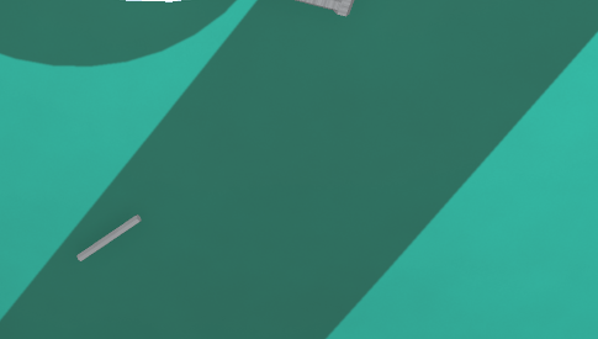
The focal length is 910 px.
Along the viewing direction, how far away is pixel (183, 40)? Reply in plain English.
It's 31.6 cm away.
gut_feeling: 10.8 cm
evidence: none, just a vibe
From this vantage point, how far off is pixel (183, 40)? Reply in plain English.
Its depth is about 31.6 cm.
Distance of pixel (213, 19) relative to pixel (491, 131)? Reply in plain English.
About 11.2 cm apart.
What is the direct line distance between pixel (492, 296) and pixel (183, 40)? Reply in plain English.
It comes to 17.2 cm.
